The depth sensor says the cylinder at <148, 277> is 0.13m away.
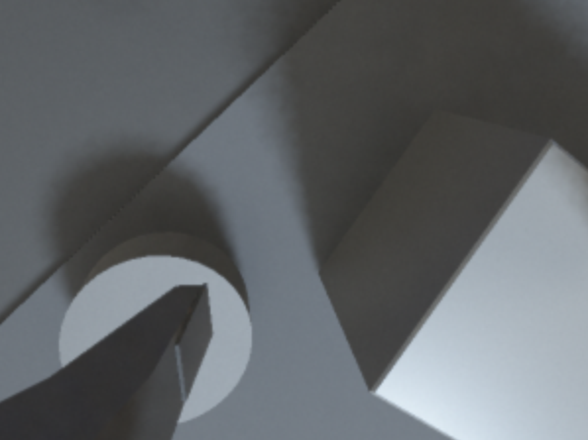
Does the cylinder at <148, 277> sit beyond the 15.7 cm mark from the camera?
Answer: nope
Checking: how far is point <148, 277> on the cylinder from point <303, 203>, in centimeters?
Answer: 3.6
